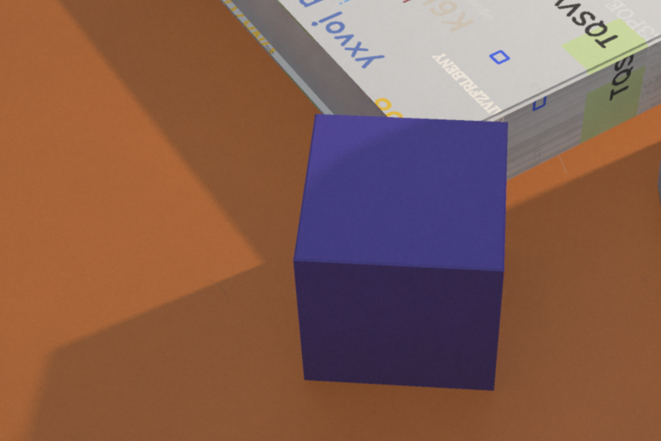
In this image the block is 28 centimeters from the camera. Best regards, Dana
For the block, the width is 4.1 centimeters.
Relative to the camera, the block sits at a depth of 28 centimeters.
